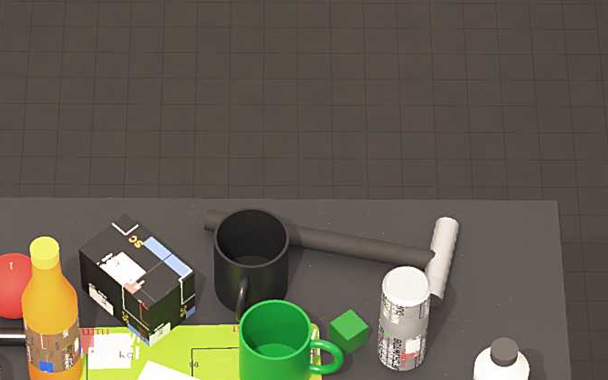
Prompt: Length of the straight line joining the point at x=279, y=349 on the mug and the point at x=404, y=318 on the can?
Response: 0.17 meters

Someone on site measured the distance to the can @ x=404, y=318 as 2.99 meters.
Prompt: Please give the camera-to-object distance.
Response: 2.99 meters

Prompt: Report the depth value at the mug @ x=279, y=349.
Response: 3.08 meters

